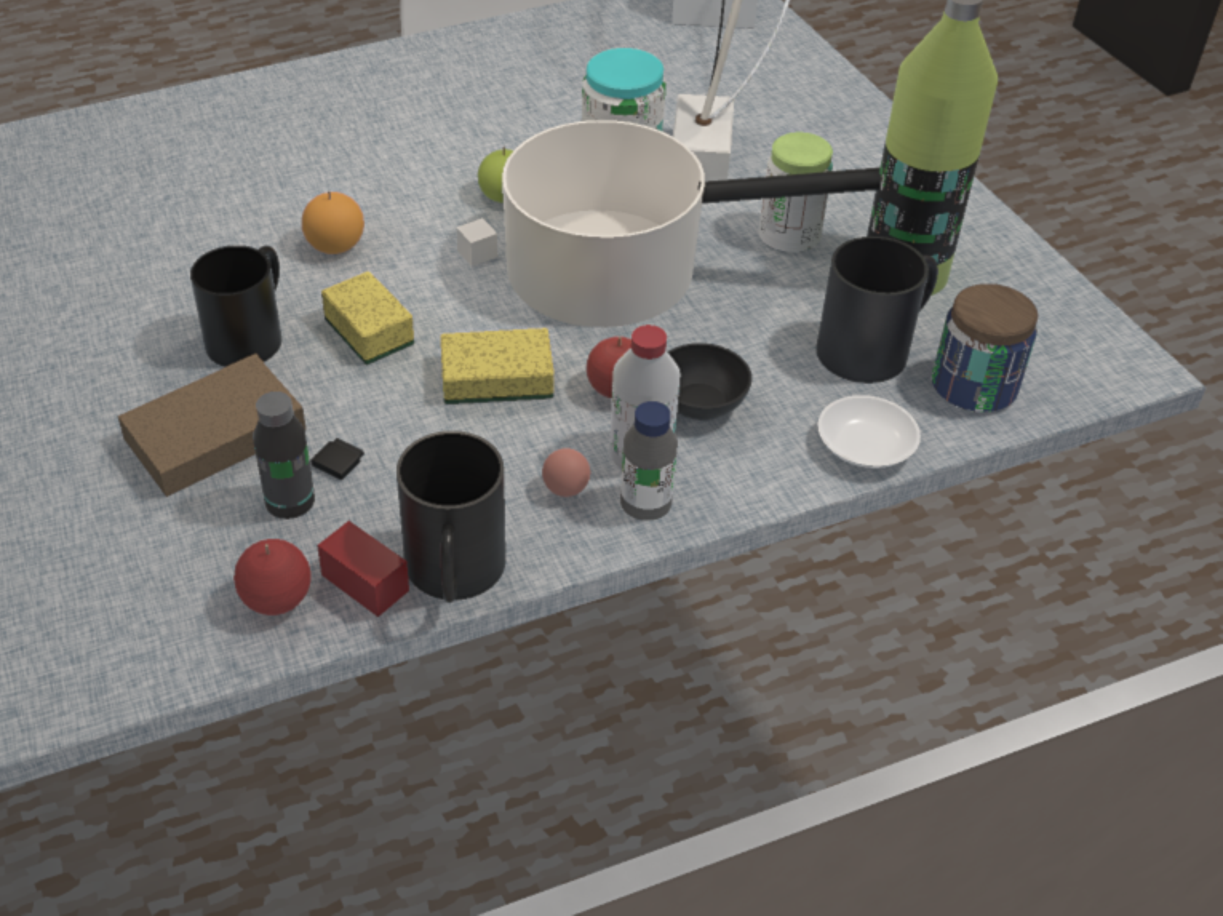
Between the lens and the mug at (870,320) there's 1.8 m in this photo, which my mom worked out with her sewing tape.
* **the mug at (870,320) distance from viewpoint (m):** 1.8
